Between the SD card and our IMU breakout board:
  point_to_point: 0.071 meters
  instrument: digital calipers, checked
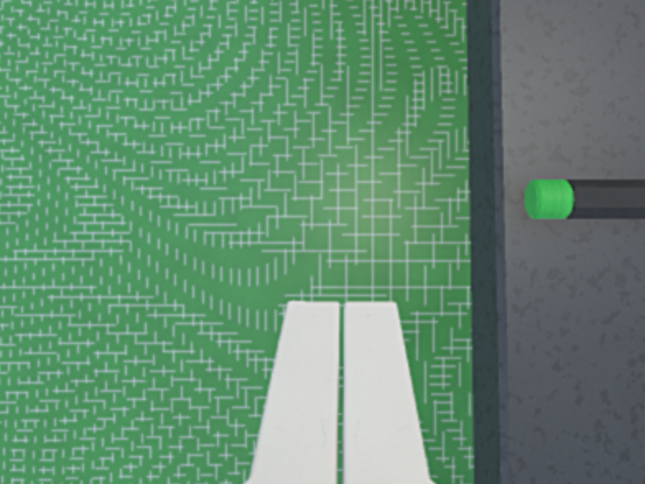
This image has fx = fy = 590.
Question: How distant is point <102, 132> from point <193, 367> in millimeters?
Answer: 380

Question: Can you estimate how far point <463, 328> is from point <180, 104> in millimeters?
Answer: 559

